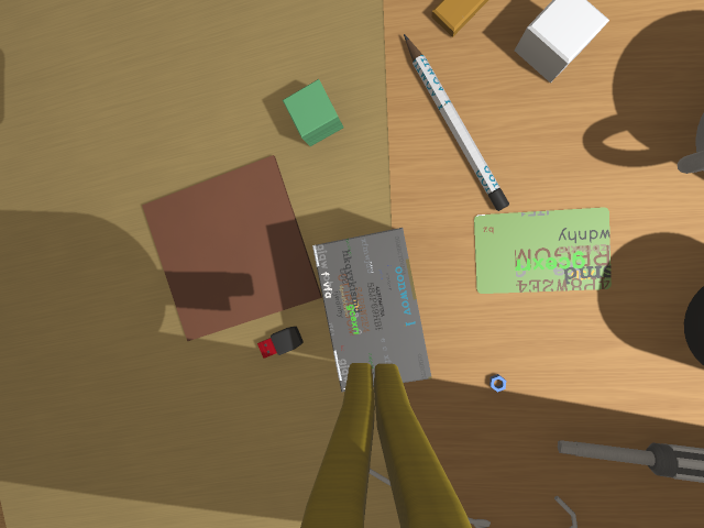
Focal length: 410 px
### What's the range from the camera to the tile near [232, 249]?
approx. 302 millimetres

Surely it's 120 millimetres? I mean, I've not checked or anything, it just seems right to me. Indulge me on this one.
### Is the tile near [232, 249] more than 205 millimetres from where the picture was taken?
yes

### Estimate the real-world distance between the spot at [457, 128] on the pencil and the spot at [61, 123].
approx. 299 millimetres

